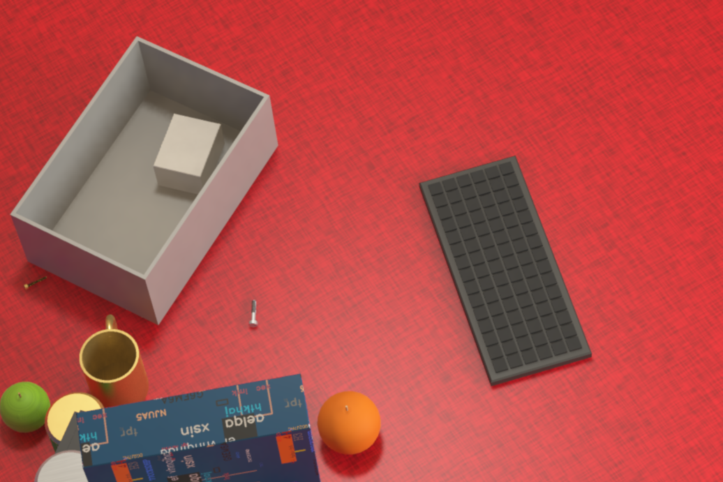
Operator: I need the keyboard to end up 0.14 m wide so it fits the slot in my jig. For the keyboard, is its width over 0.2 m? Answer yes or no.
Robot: no
